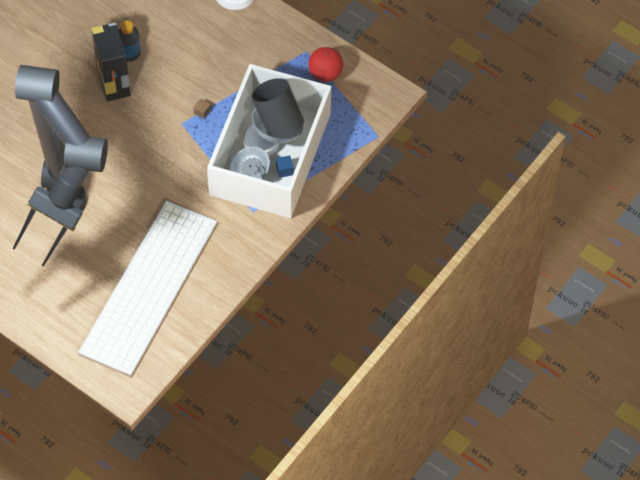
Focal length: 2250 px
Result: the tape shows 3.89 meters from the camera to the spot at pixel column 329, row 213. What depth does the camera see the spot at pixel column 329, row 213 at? Based on your figure, 3.89 meters.
